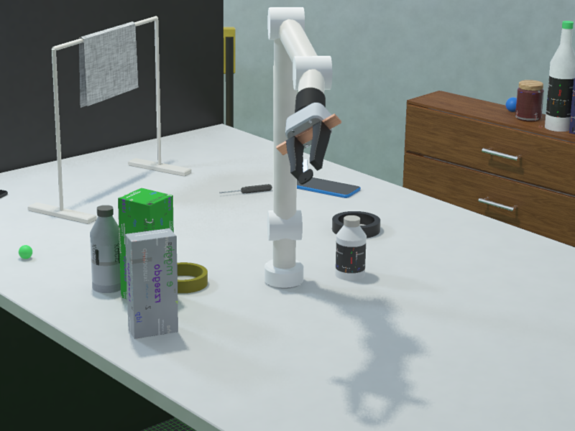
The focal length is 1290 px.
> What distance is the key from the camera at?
1.98 m
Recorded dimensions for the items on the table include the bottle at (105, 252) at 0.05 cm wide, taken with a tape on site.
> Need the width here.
That 0.05 cm doesn't fit this picture. I'd estimate 0.05 m.
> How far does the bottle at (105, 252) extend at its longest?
0.16 m
